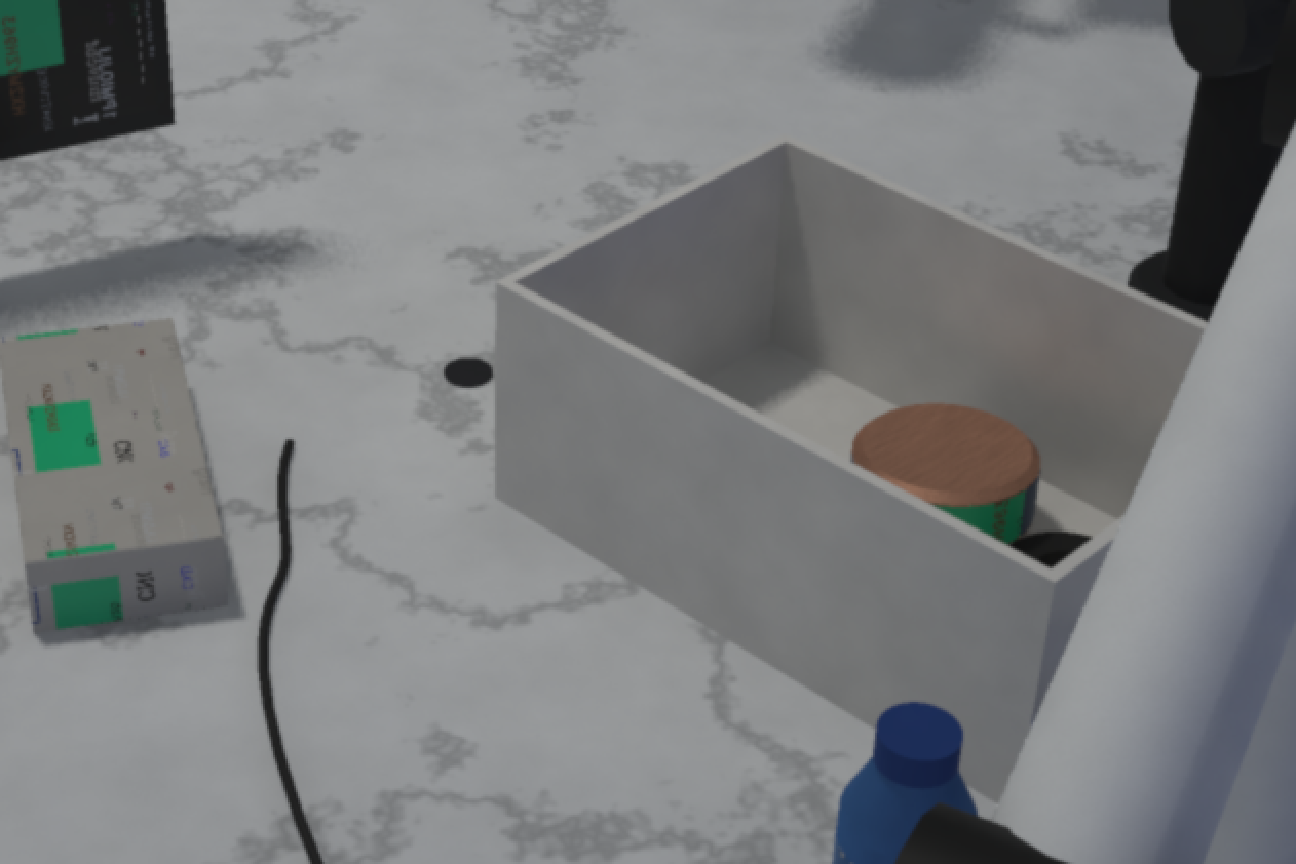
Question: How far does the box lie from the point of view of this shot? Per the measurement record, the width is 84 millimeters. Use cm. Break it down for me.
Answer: True size = 8.4 cm (your figure)
Edges: (16, 485), (203, 461)
Size in the image = √((203 − 16)² + (485 − 461)²) = 189 px
Focal length ≈ 2480 px
Depth = focal length × true size / size in the image = 2480 × 8.4 / 189 = 110.2 cm
